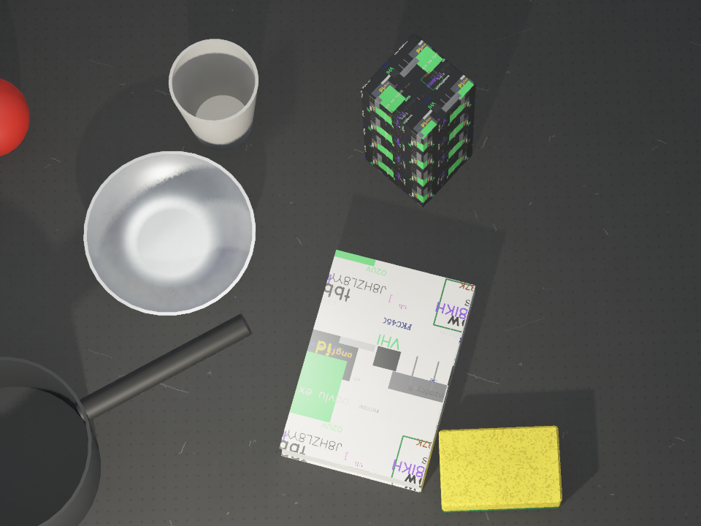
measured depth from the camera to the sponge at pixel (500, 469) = 2.47 m
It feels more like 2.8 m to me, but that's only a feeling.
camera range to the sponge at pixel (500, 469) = 2.47 m
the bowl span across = 0.16 m
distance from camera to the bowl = 2.57 m
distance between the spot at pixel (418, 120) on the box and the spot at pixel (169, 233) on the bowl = 0.31 m
